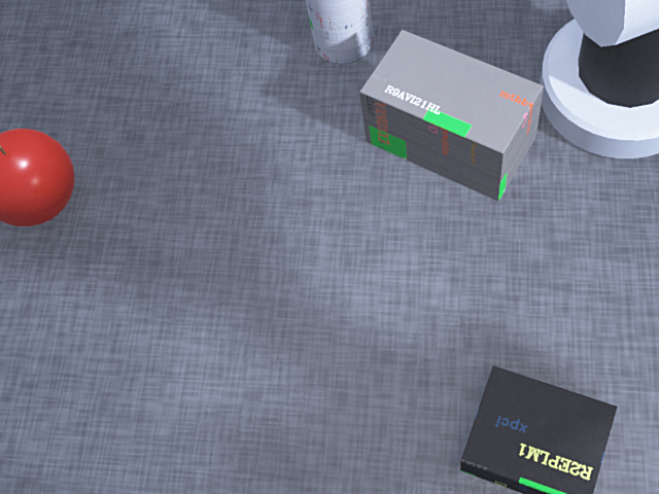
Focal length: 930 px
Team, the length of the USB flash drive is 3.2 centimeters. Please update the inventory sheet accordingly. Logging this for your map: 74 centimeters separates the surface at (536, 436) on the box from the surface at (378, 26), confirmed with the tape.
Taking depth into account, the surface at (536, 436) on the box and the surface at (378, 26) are 74 centimeters apart.
